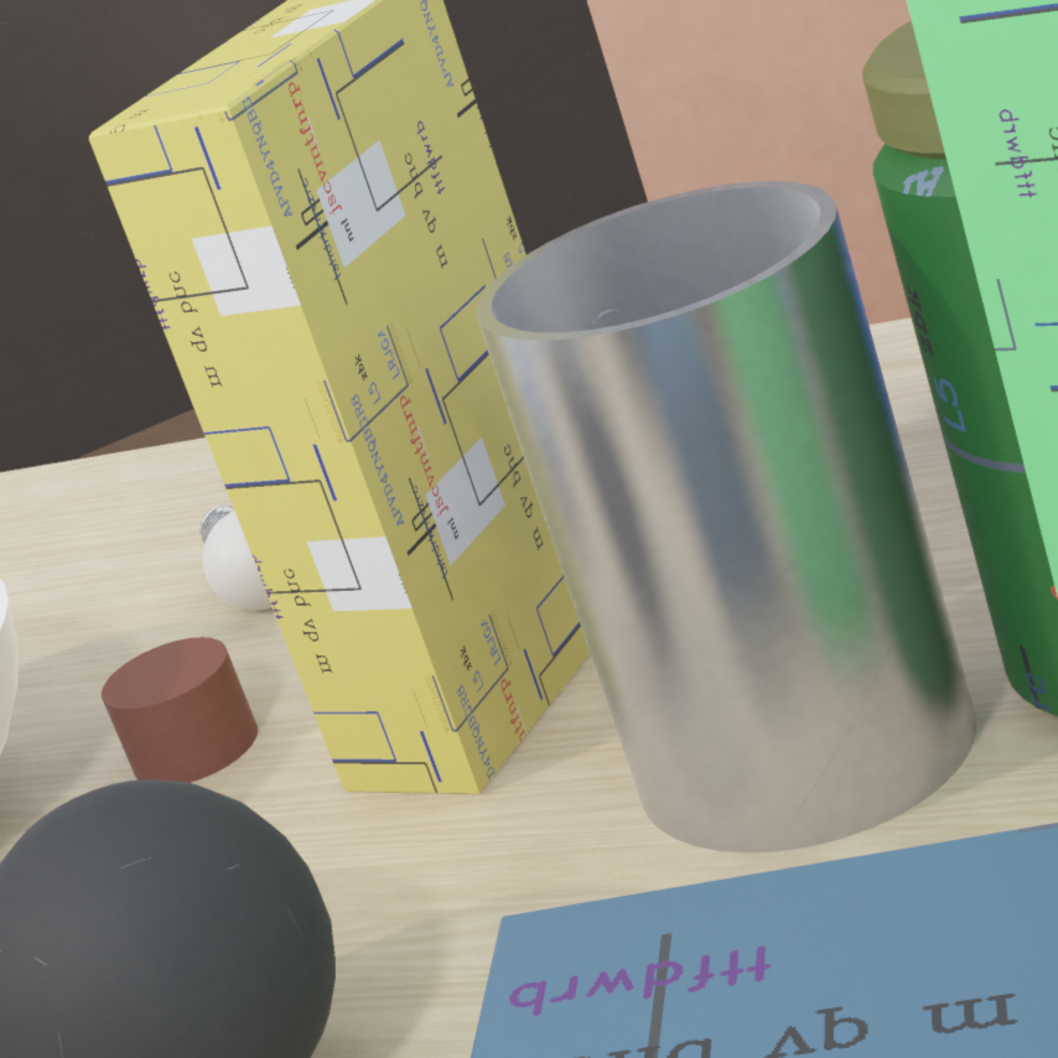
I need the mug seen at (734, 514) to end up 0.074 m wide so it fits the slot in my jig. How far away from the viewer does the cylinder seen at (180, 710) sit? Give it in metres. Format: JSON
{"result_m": 0.572}
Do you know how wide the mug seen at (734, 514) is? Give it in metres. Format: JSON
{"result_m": 0.067}
